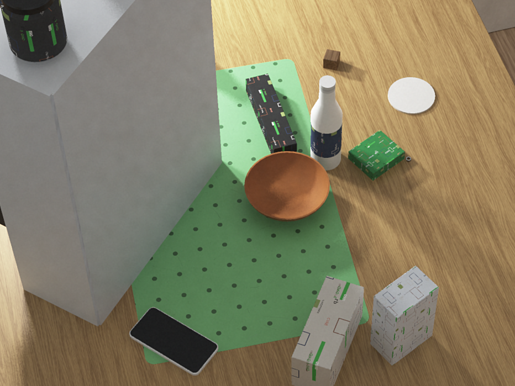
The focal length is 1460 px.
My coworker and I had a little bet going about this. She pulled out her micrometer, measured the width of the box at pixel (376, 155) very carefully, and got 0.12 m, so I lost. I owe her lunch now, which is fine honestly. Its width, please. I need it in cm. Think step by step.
Real size = 12.0 cm (given)
No estimate is needed, so the answer is 12.0 cm.
